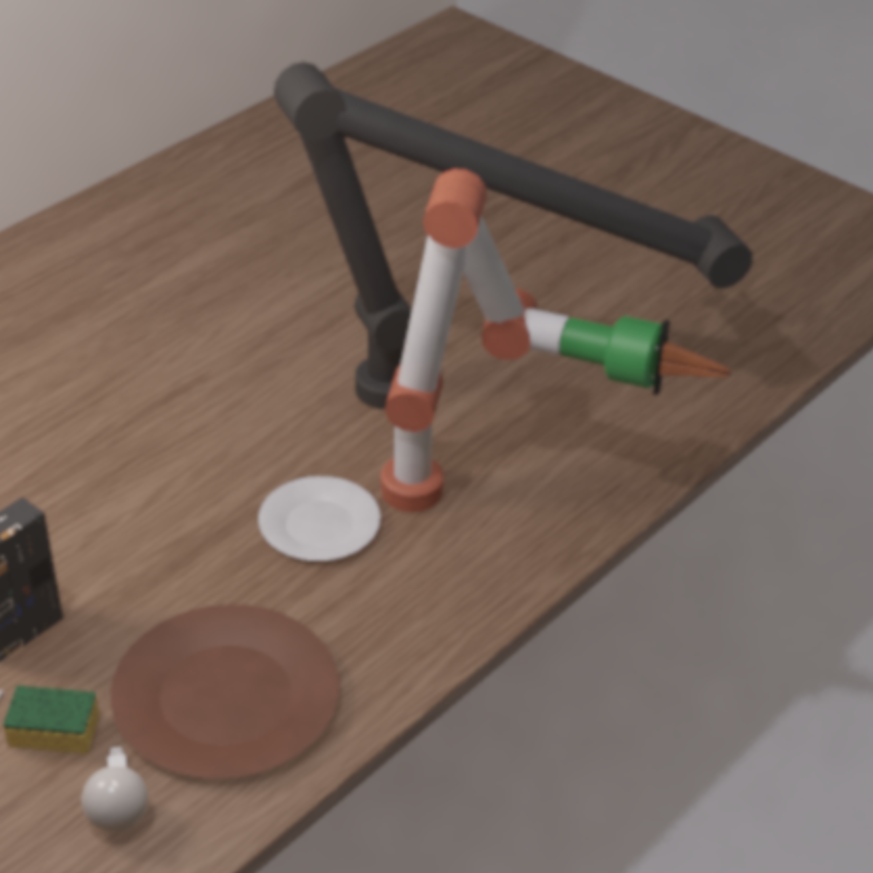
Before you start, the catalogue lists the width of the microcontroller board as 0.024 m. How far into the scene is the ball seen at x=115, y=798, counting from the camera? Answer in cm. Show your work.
Physical size ~ 6.4 cm
Opposite edges: (82, 799), (147, 799)
Size in pixels = 147 - 82 = 65 px
Focal length ~ 1690 px
Distance = focal length * physical size / size in pixels = 1690 * 6.4 / 65 = 166.4 cm
